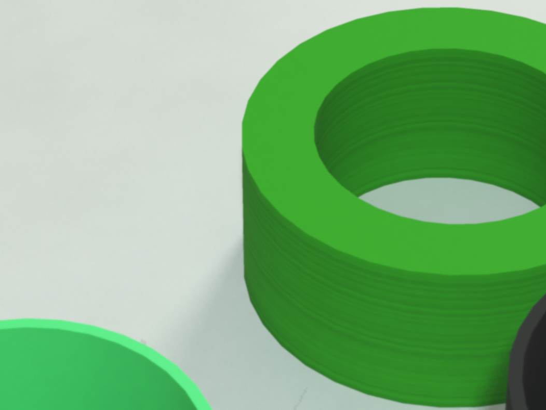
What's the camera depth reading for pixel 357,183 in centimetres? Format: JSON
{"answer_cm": 73.5}
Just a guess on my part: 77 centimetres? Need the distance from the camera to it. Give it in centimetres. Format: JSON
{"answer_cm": 73.5}
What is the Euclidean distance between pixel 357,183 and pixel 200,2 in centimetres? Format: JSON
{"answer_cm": 10.9}
